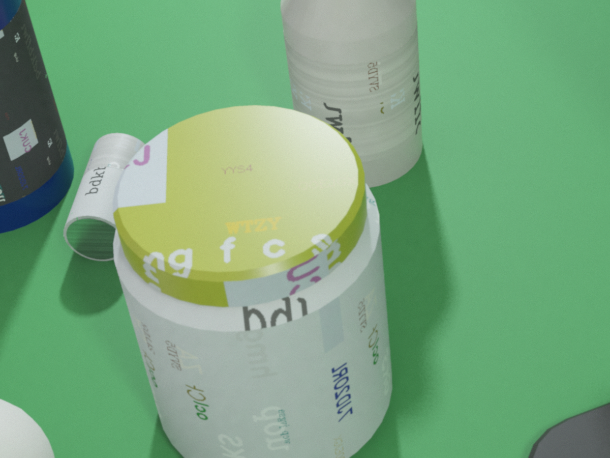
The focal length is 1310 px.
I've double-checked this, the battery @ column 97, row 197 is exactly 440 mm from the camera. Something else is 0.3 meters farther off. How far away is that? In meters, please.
0.74 meters

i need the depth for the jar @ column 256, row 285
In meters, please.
0.318 meters

